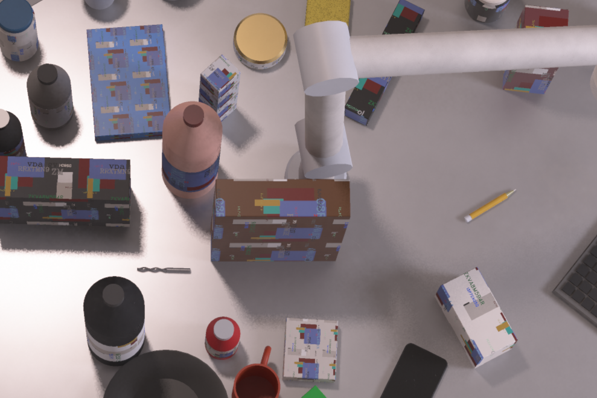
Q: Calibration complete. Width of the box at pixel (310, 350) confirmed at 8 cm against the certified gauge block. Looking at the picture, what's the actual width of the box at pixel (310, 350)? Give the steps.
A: Physical size = 8.0 cm, as given
There's nothing to calculate: the width is 8.0 cm.
